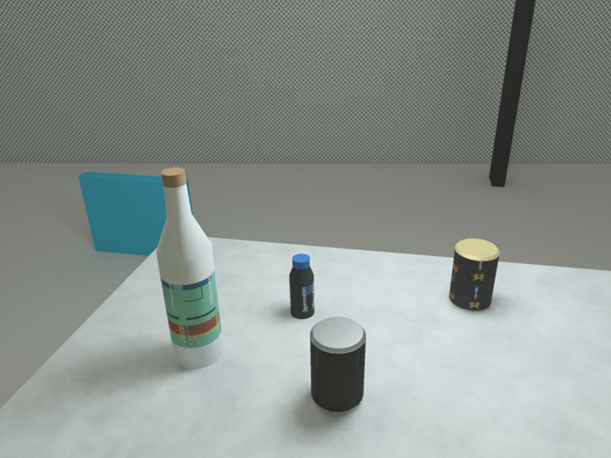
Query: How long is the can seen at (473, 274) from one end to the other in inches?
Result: Approx. 4.9 in
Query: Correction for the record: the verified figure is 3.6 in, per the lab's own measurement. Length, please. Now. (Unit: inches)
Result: 3.6 in
